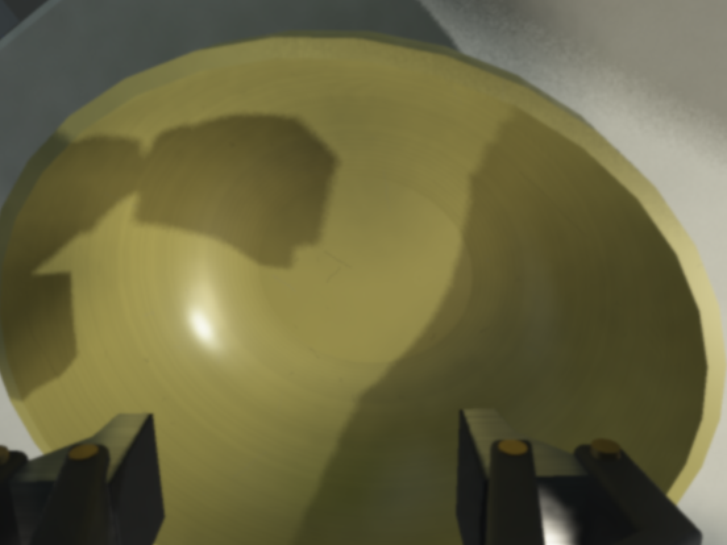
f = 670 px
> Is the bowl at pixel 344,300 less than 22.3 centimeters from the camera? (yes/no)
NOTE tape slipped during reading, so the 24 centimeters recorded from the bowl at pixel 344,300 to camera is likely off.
yes
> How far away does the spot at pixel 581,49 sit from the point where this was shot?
14.7 centimeters.
